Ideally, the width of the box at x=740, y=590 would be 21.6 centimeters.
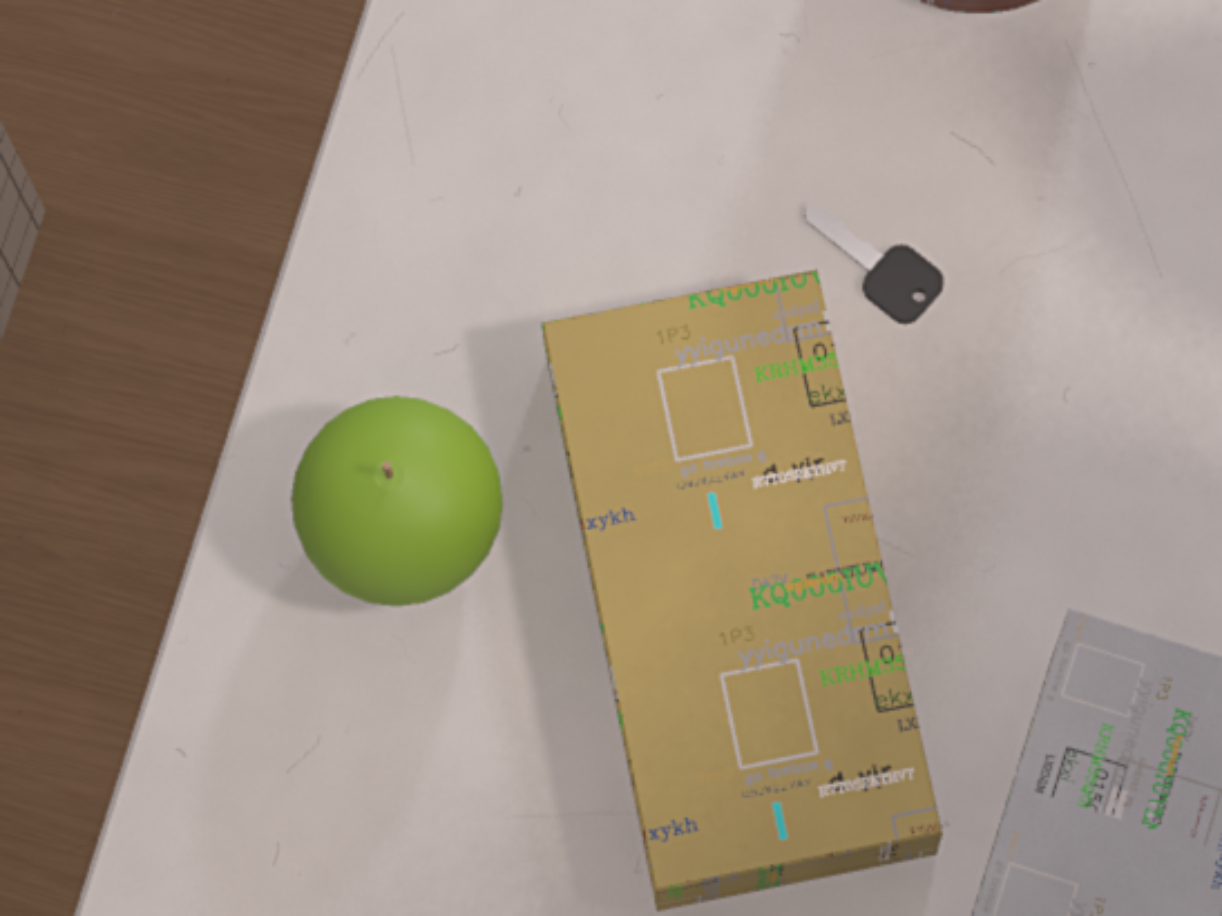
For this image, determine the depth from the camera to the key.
122.9 centimeters
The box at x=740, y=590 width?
8.5 centimeters
